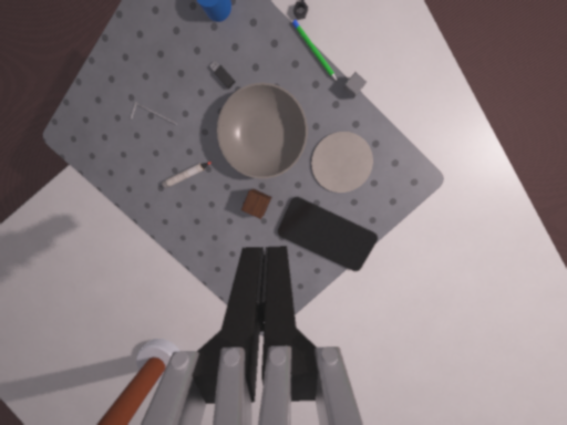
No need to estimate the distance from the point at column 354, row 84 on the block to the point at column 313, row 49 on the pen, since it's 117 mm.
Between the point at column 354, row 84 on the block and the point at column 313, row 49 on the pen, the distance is 117 mm.
